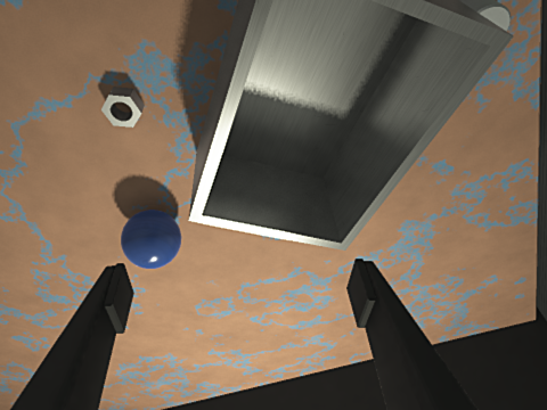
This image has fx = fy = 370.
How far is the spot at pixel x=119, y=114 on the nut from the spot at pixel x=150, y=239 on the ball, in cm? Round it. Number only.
11
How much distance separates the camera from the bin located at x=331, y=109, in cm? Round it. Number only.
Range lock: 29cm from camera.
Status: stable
29
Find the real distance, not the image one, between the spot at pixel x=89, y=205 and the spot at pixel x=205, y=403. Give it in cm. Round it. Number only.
53
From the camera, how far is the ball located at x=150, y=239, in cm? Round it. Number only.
31
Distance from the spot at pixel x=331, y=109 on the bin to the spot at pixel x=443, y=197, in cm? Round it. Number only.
16
